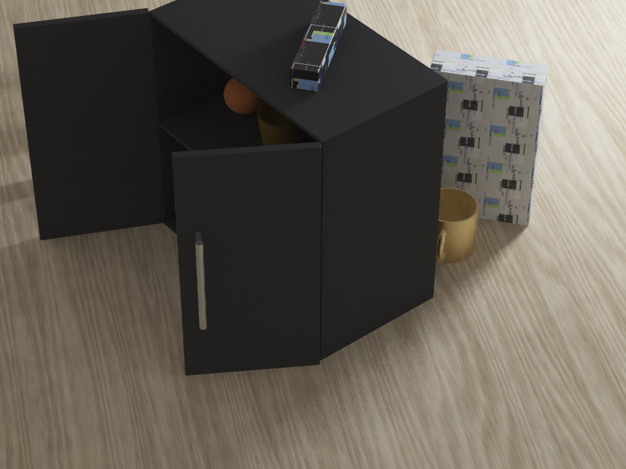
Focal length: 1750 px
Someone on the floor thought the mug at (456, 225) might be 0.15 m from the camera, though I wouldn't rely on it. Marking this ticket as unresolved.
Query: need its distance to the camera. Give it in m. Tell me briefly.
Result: 2.77 m, roughly.
